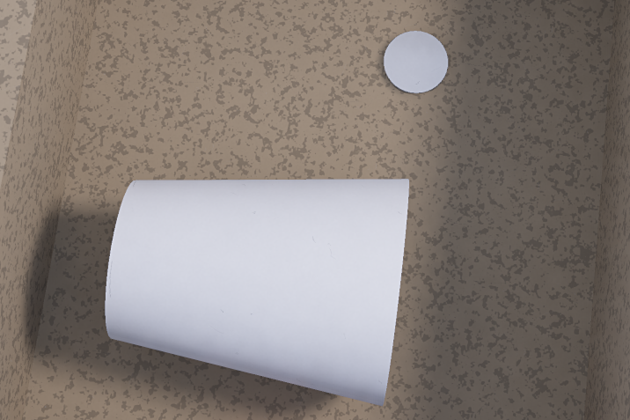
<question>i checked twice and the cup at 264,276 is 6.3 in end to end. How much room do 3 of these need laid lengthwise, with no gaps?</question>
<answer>18.9 in.</answer>
